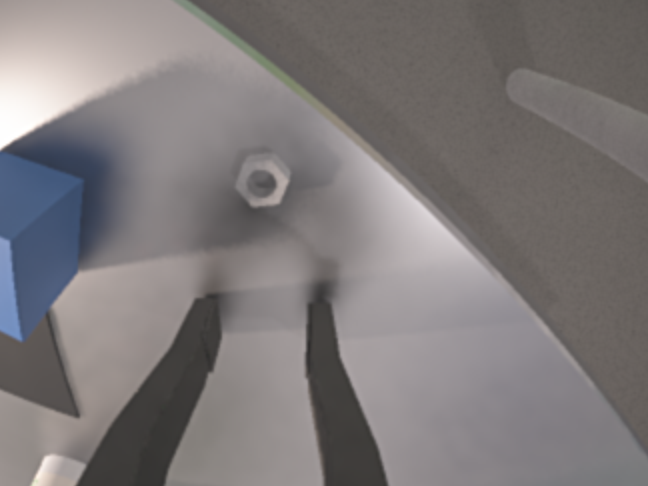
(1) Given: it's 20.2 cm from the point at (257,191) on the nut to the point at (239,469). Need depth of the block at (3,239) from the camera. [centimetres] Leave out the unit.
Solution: 9.9
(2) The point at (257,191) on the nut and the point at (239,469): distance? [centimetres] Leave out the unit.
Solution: 20.2
